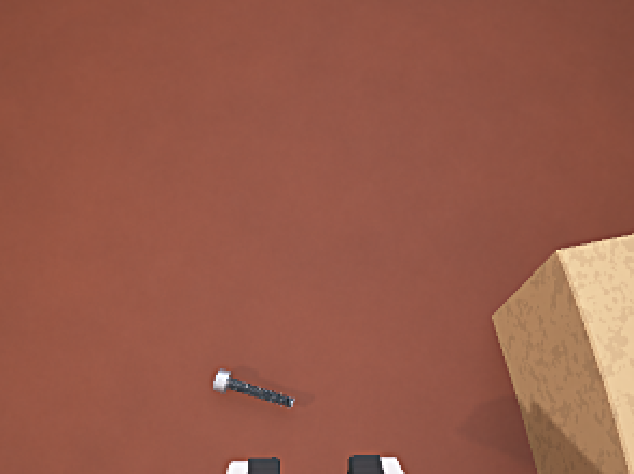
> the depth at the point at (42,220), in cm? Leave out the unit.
20.3
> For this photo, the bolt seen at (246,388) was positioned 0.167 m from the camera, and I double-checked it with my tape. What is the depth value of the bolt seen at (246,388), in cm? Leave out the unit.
16.7
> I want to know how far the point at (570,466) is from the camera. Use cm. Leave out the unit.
14.2
